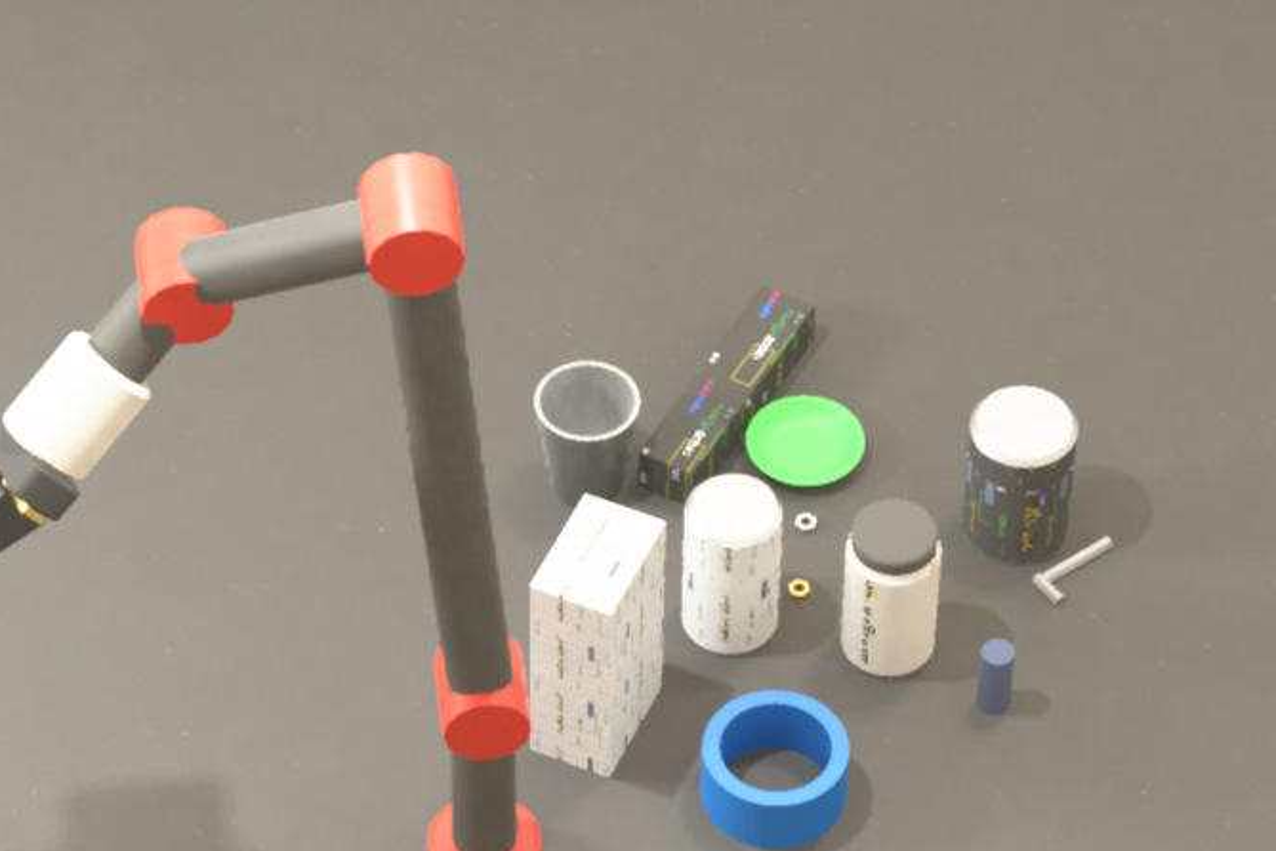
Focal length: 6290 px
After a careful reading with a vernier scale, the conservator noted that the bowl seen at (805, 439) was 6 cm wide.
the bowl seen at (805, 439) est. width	6 cm
